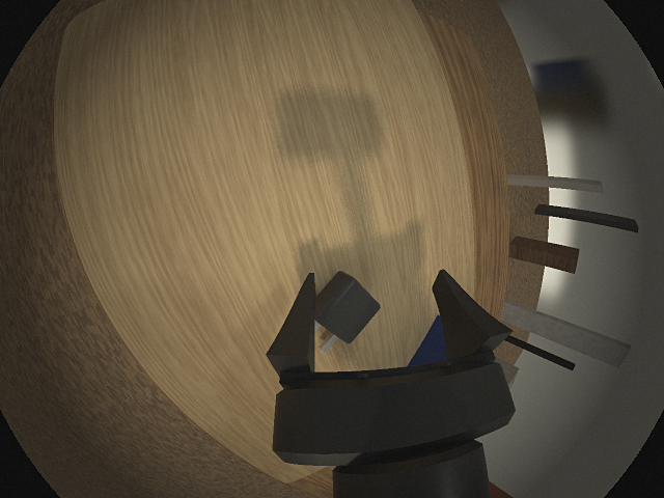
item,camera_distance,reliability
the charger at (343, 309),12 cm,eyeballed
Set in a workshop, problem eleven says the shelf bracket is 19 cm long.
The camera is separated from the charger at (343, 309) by 16.2 cm.
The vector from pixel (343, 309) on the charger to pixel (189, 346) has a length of 12 cm.
